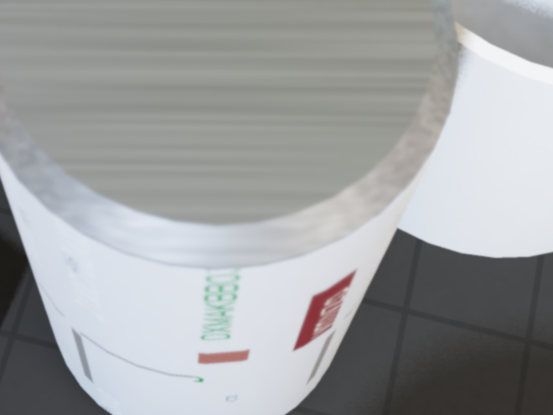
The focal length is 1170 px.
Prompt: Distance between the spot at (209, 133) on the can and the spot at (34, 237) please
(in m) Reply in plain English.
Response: Taking depth into account, the spot at (209, 133) on the can and the spot at (34, 237) are 0.036 m apart.

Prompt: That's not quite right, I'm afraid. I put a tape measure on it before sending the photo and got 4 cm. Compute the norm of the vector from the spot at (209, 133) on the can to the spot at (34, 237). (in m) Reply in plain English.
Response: The distance from the spot at (209, 133) on the can to the spot at (34, 237) is 0.04 m.

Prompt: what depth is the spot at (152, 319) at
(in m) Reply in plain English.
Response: The distance between the lens and the spot at (152, 319) is 0.189 m.

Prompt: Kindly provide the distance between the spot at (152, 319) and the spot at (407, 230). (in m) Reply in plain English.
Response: From the spot at (152, 319) to the spot at (407, 230) it is 0.132 m.

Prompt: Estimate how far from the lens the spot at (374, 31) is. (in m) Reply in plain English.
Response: Relative to the camera, the spot at (374, 31) sits at a depth of 0.174 m.

